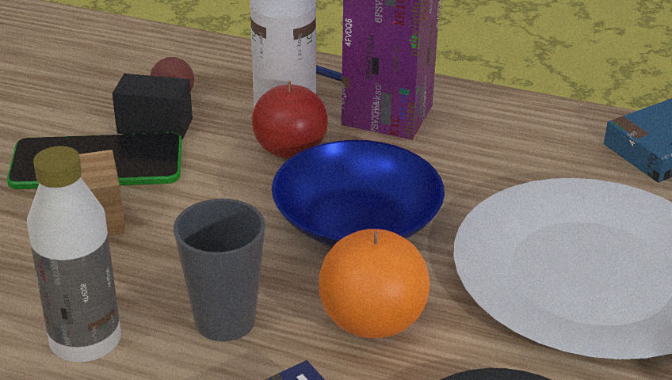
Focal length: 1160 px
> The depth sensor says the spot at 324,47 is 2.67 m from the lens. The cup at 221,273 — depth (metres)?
Depth: 0.84 m.
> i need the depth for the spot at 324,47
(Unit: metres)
That's 2.67 m.
